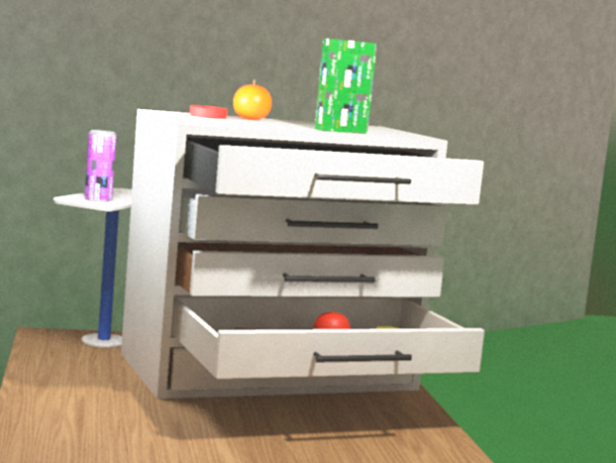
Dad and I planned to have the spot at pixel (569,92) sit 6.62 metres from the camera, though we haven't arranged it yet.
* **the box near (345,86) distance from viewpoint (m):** 2.04
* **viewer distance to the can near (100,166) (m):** 2.14
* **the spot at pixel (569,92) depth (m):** 6.69
